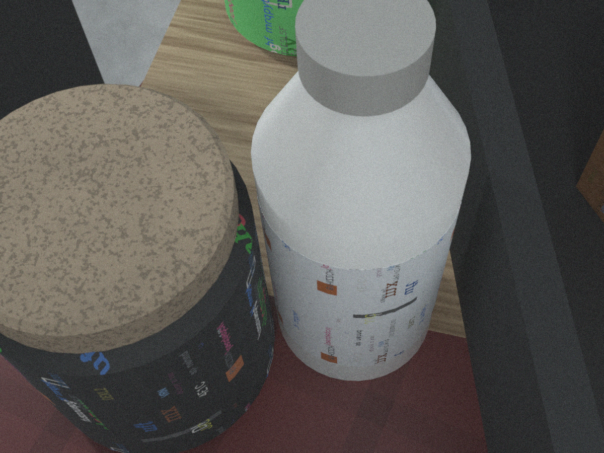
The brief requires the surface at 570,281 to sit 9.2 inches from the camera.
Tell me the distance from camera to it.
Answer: 11.3 inches
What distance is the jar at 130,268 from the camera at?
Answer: 7.2 inches
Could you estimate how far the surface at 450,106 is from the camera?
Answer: 7.7 inches
